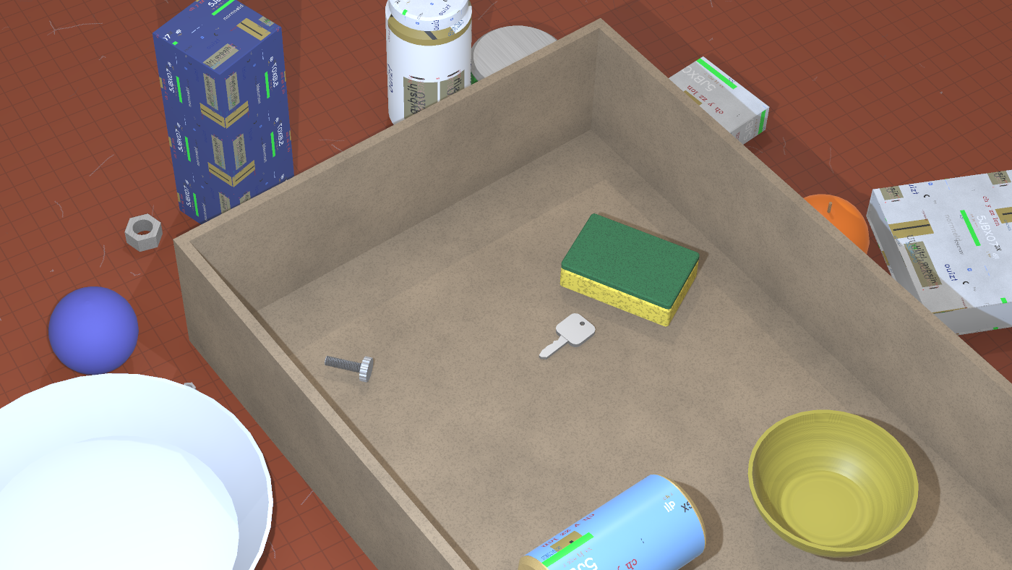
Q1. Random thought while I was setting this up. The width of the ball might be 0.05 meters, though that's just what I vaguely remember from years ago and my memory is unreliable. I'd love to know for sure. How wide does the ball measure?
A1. Around 0.07 meters.

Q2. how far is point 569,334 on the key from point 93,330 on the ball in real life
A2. Around 0.36 meters.

